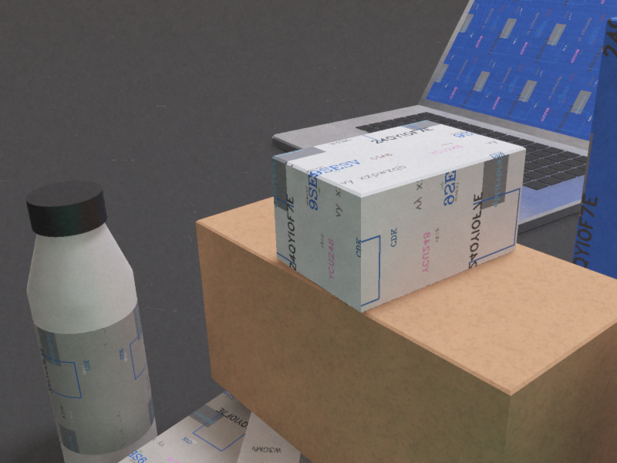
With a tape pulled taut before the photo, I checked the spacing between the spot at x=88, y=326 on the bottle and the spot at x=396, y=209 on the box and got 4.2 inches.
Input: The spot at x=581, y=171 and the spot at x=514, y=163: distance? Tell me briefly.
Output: 12.8 inches
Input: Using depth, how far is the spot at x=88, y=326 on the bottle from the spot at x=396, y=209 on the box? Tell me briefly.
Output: Based on your figure, 4.2 inches.
